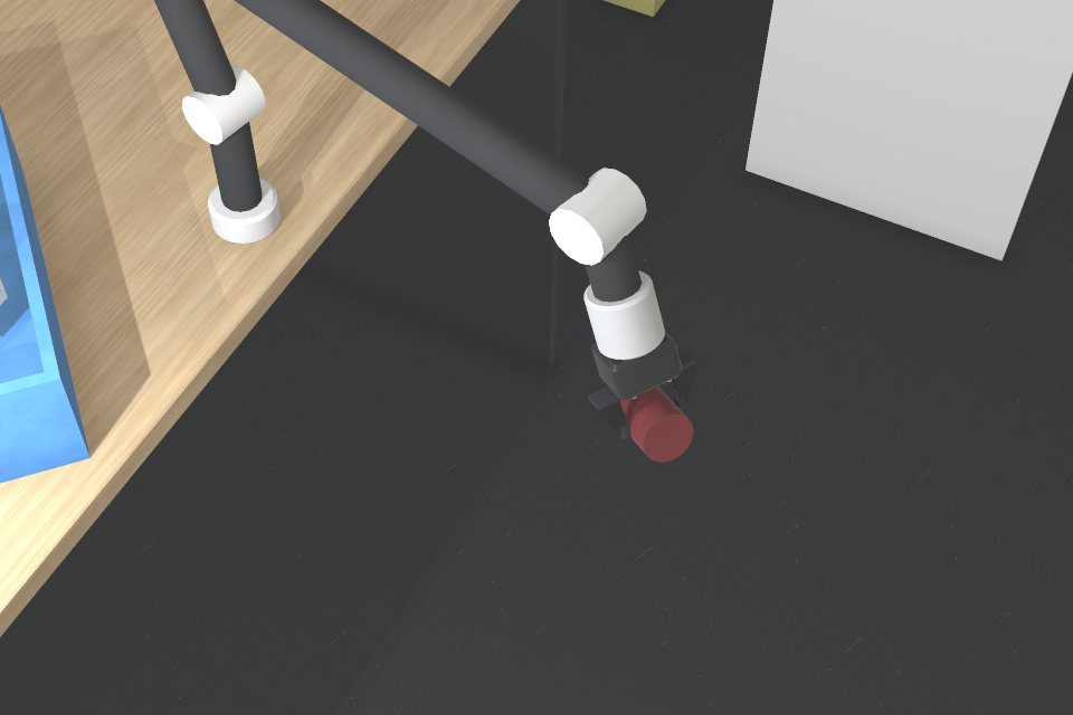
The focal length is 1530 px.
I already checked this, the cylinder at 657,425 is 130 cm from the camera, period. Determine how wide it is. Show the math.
Depth ≈ 130.0 cm (your figure)
Opposite edges: (635, 399), (681, 453)
Size in pixels = sqrt((681 - 635)^2 + (453 - 399)^2) = 71 px
Real size = depth * size in pixels / focal length = 130.0 * 71 / 1530 = 6.0 cm
